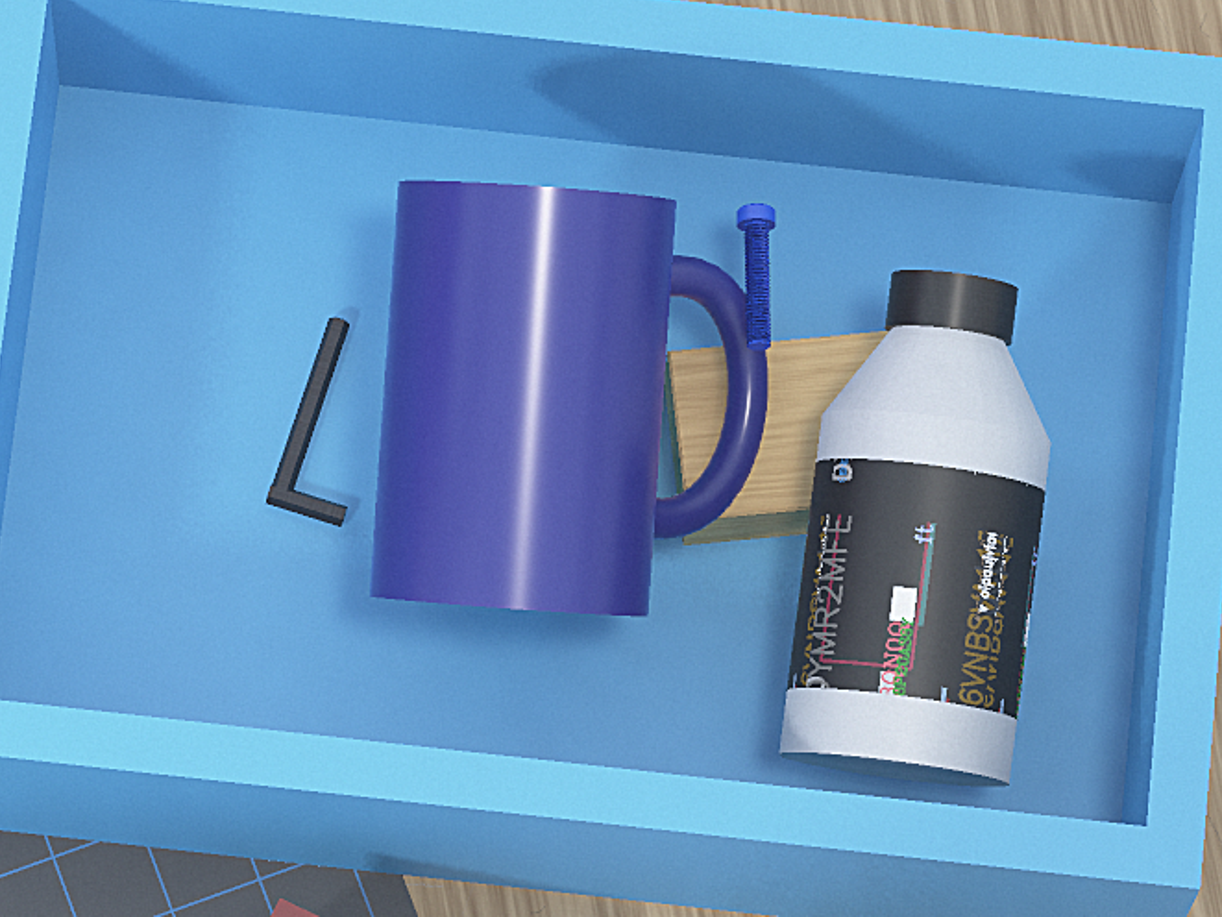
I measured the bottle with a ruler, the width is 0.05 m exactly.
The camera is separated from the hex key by 1.71 m.
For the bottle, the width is 0.05 m.
